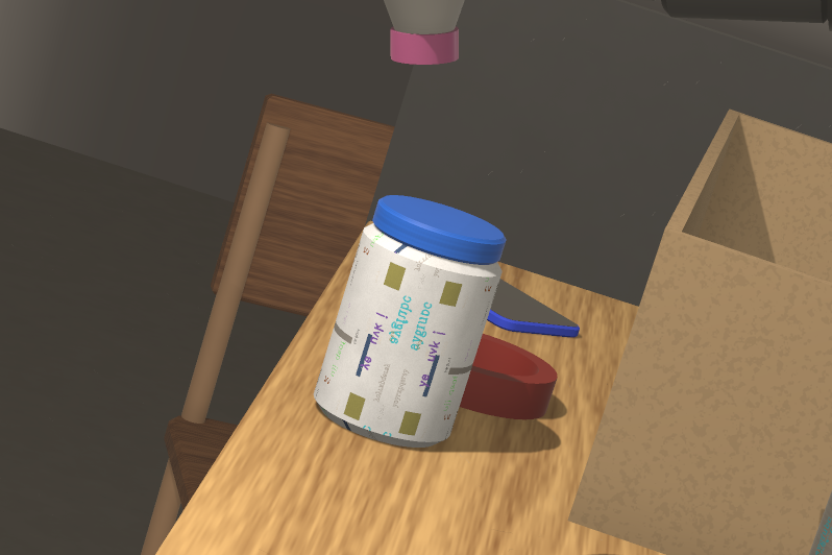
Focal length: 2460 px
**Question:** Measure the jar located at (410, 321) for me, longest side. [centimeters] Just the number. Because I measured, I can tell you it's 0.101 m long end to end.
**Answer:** 10.1

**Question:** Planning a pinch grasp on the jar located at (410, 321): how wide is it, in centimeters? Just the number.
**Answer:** 5.8

